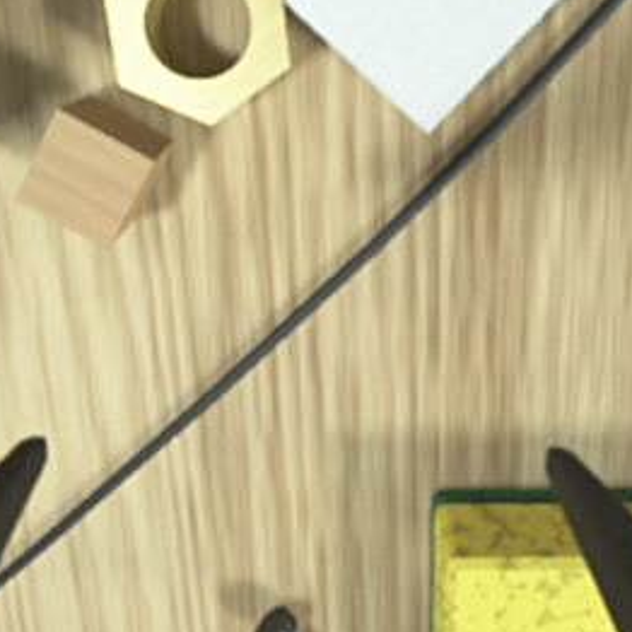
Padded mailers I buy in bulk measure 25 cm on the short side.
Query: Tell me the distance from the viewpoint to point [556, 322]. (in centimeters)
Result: 21.2
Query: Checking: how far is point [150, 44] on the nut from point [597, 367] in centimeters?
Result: 14.5
